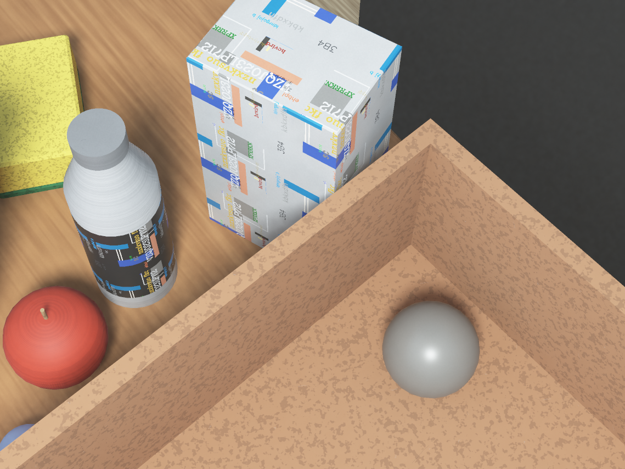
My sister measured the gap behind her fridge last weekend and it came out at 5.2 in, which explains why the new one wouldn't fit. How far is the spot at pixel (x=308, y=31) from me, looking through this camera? Approx. 21.9 in
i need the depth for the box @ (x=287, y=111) Approx. 21 in
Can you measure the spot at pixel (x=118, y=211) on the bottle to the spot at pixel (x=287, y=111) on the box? Approx. 4.3 in
